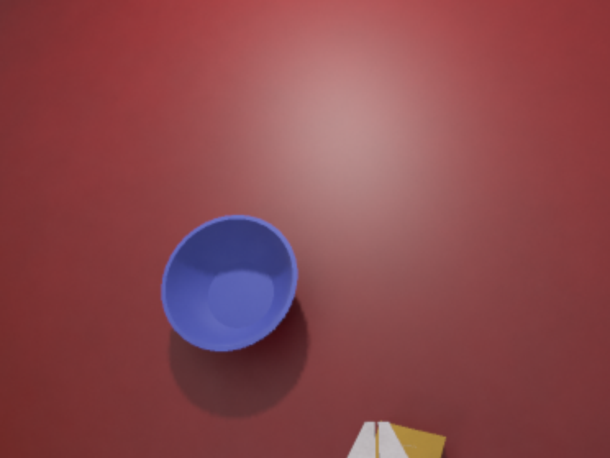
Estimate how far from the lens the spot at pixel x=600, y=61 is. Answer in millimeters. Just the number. 385
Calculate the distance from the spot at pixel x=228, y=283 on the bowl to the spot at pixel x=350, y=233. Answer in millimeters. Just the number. 94
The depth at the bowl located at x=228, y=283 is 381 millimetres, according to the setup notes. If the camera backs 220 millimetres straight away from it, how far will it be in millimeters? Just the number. 601
